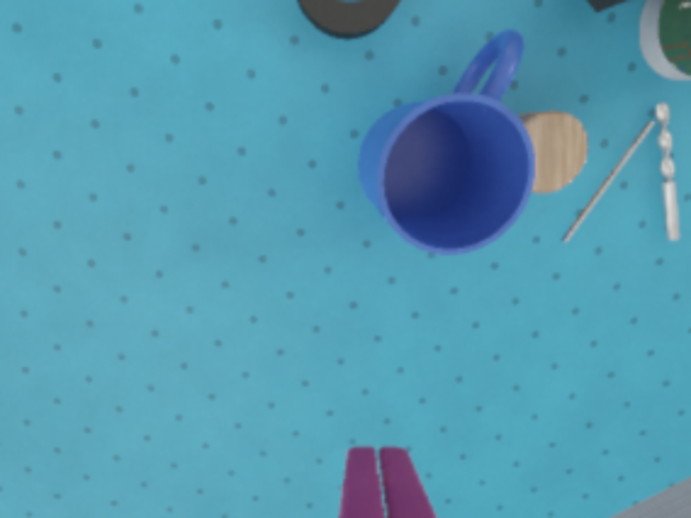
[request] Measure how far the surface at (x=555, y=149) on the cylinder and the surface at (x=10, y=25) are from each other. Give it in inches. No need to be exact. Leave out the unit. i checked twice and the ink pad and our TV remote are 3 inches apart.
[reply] 12
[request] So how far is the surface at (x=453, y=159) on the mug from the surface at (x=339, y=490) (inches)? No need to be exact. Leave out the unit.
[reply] 10
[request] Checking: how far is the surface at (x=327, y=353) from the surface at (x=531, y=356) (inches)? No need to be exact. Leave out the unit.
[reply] 6
